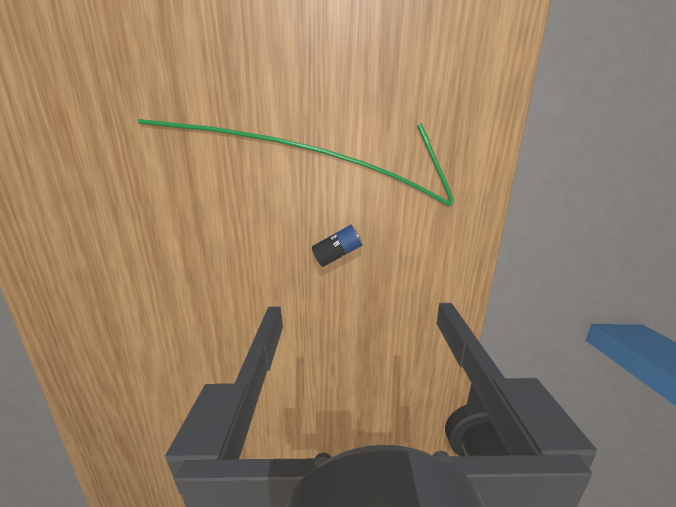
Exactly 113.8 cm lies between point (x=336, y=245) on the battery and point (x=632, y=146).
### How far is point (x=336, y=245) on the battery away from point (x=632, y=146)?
A string stretched from point (x=336, y=245) on the battery to point (x=632, y=146) would measure 113.8 cm.

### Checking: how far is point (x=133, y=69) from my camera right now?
The scene depth at point (x=133, y=69) is 19.4 cm.

